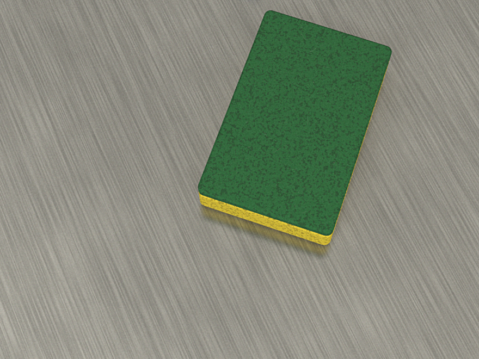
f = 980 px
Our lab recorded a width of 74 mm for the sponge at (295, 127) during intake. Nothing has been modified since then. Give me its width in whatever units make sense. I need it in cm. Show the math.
Actual size = 7.4 cm, as given
No estimate is needed, so the answer is 7.4 cm.
